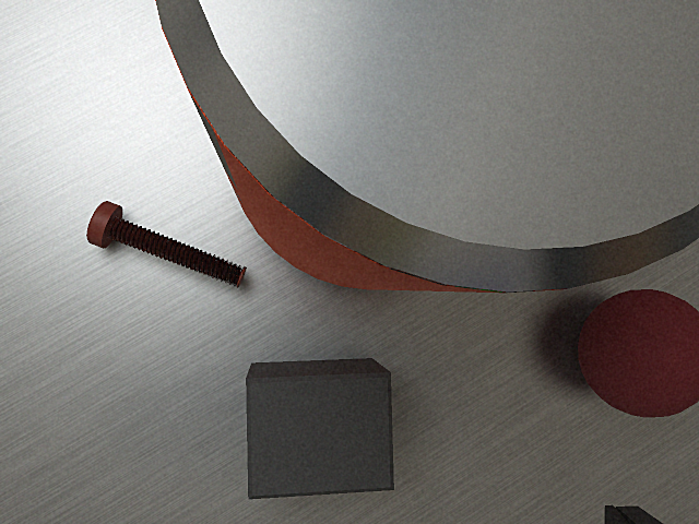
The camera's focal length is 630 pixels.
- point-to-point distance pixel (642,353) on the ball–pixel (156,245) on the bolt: 0.118 metres.
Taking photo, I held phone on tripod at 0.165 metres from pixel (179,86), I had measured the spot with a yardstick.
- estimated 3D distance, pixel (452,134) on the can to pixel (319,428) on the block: 0.092 metres.
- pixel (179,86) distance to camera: 0.165 metres.
